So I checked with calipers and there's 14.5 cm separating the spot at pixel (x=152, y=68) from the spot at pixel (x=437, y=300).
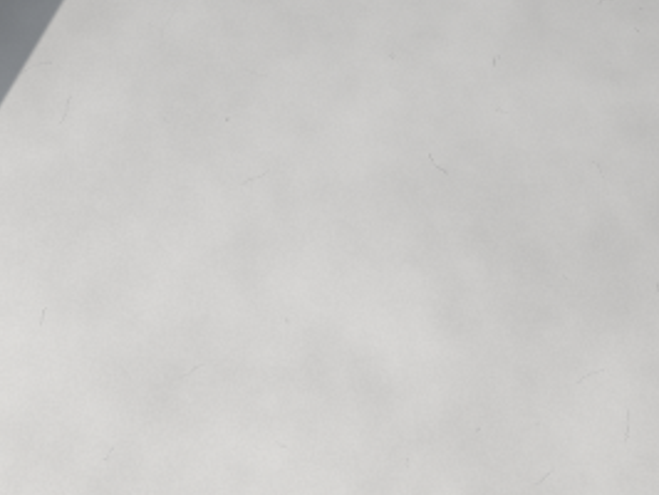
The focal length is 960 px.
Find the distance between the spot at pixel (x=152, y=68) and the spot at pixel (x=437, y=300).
14.5 cm.
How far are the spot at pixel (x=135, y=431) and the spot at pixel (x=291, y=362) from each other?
6.2 cm.
